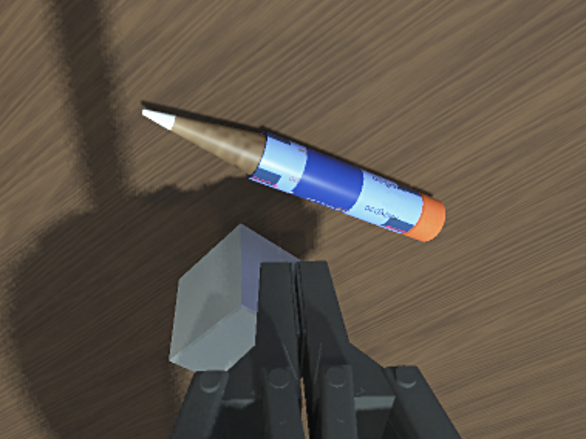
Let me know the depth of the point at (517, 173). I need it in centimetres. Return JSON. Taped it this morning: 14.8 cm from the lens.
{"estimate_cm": 14.8}

